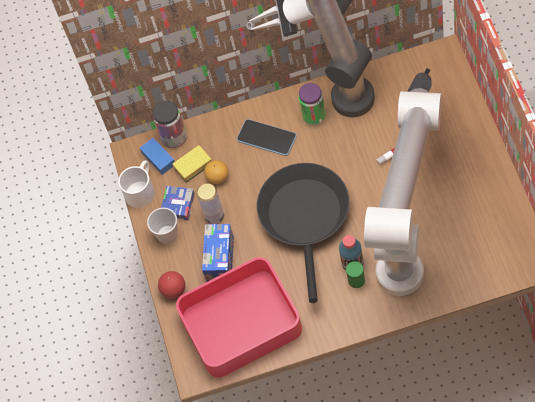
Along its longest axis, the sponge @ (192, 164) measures 0.09 m.
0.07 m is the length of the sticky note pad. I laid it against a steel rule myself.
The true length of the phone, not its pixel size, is 0.15 m.
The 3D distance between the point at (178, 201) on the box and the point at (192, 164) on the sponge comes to 0.11 m.
